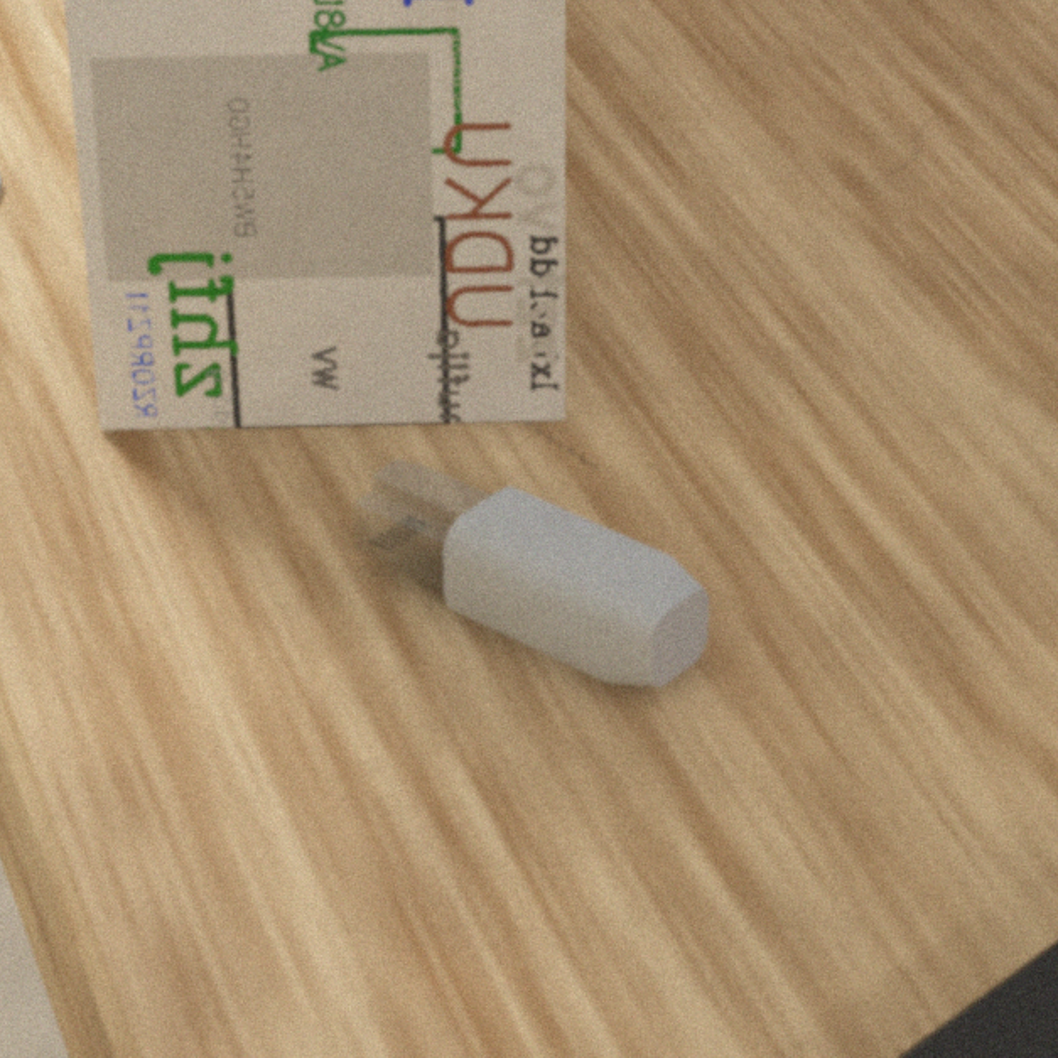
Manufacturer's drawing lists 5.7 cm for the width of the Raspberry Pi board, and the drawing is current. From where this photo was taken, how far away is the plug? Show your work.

Actual span ≈ 1.6 cm
Edge pixels: (502, 633), (559, 509)
Span in pixels = √((559 - 502)² + (633 - 509)²) = 136 px
Focal length ≈ 3580 px
Distance from the camera = focal length × actual span / span in pixels = 3580 × 1.6 / 136 = 42.1 cm
